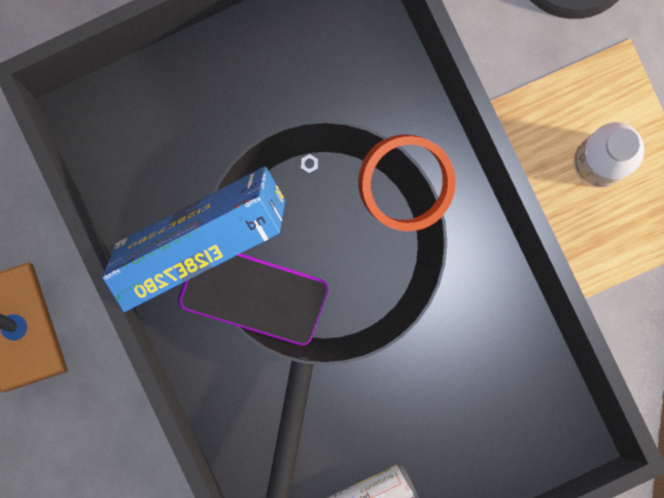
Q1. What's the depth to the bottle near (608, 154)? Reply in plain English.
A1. The z-distance from the camera to the bottle near (608, 154) is 1.86 meters.

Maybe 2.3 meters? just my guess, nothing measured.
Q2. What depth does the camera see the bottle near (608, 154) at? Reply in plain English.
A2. The camera sees the bottle near (608, 154) at a depth of 1.86 meters.

